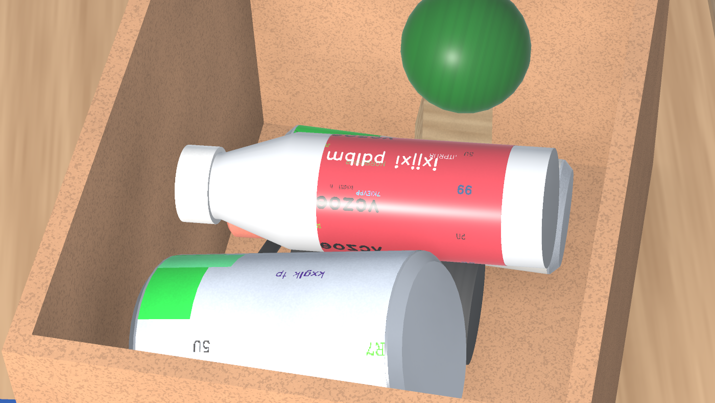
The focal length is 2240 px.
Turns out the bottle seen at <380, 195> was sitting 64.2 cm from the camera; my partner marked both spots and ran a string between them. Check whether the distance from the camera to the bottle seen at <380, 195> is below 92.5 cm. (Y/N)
Y.

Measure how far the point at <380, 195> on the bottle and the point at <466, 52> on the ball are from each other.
10.7 cm.

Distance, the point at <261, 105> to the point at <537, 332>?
14.2 cm.

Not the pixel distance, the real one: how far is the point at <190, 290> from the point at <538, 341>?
18.5 cm.

